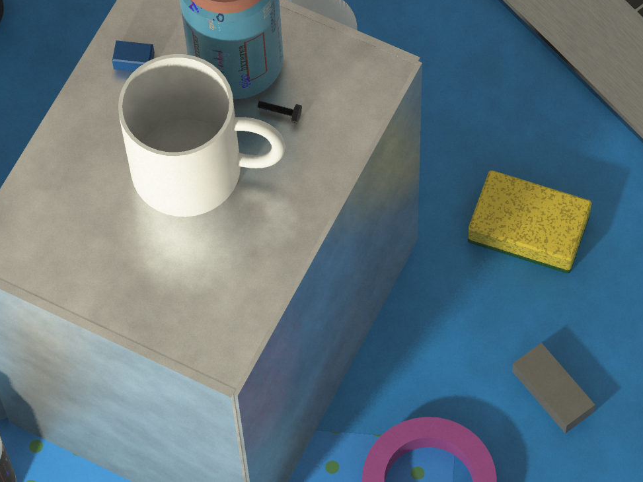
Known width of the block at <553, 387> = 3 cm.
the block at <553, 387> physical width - 3 cm
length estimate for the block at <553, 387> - 6 cm
